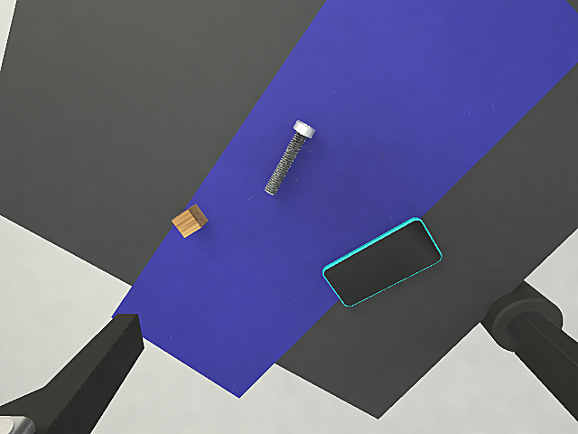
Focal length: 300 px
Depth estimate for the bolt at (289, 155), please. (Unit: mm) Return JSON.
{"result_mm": 359}
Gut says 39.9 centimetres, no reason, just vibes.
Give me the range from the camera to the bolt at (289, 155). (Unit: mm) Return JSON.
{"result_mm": 359}
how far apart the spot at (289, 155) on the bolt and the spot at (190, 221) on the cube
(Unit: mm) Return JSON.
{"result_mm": 152}
